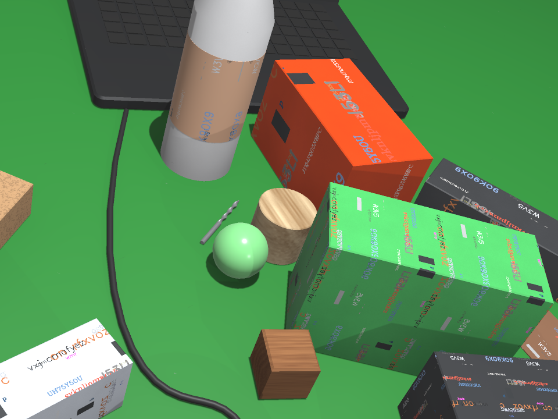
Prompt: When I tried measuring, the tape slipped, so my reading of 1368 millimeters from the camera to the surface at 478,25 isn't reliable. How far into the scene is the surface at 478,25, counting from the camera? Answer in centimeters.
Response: 101.3 centimetres

